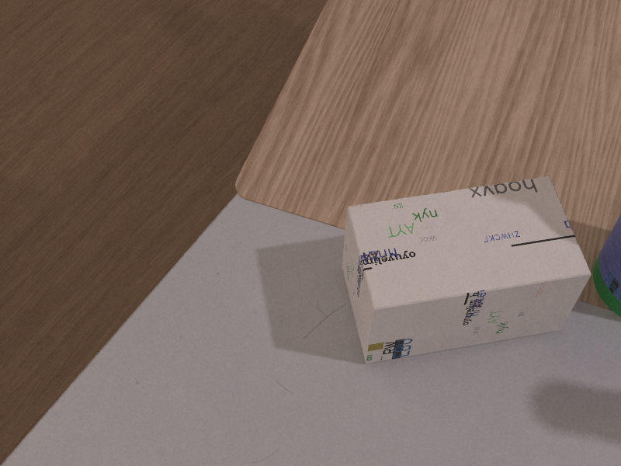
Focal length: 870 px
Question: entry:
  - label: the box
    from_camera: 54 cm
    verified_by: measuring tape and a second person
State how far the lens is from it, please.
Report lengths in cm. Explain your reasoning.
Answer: Distance from the camera = 54.0 cm (from the question)
No estimate is needed, so the answer is 54.0 cm.
